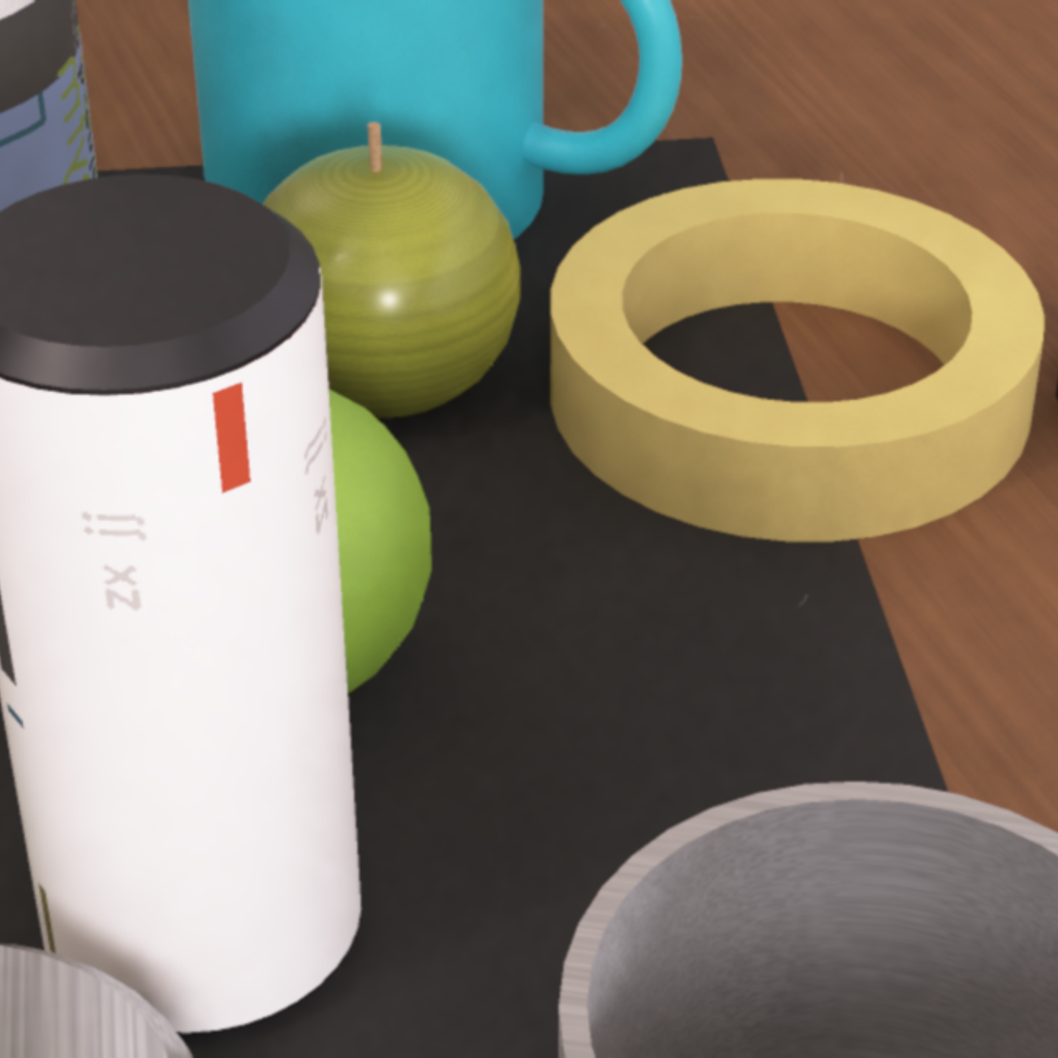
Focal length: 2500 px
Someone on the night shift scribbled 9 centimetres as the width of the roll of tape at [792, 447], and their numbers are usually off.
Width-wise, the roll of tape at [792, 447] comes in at 10.3 centimetres.
